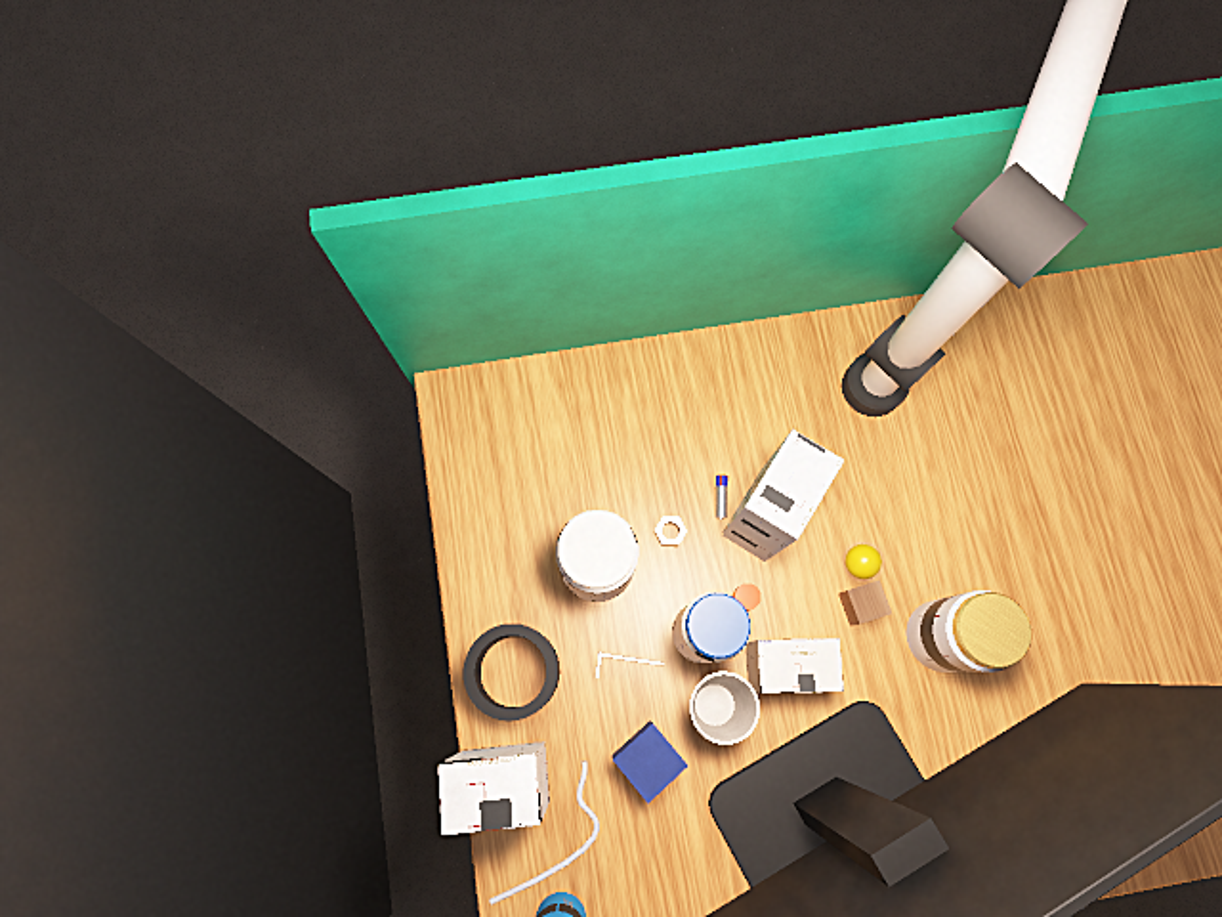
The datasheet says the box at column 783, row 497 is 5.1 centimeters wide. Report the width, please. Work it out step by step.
Physical size = 5.1 cm (your figure)
No estimate is needed, so the answer is 5.1 cm.
